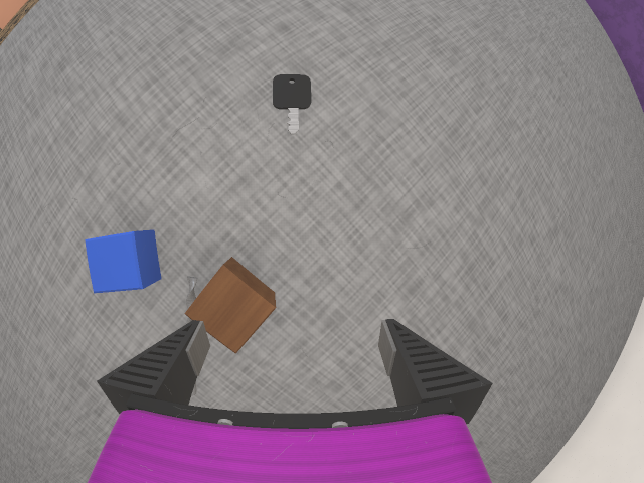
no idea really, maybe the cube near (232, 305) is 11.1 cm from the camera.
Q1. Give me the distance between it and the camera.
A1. Approximately 13.5 cm.

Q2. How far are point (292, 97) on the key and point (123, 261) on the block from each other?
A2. Approximately 14.3 cm.

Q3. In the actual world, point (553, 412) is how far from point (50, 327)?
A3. Approximately 61.7 cm.

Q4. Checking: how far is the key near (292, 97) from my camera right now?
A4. Approximately 16.4 cm.

